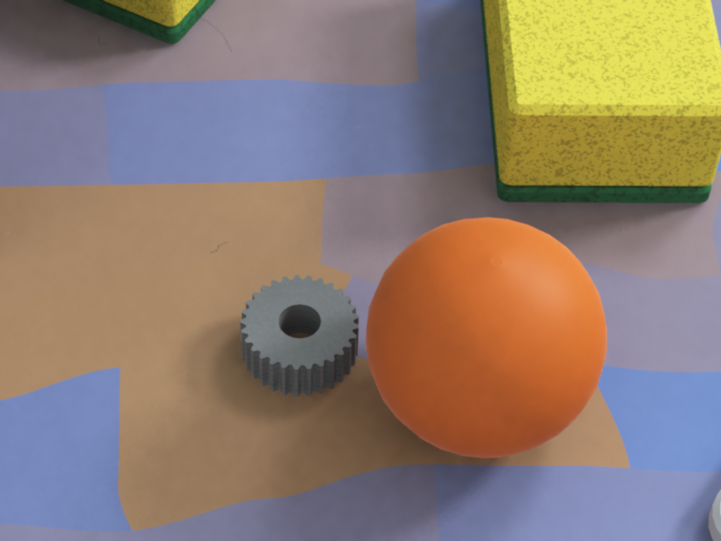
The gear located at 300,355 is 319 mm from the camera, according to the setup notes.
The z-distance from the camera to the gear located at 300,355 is 319 mm.
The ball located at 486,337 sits 286 mm from the camera.
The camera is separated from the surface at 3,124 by 367 mm.
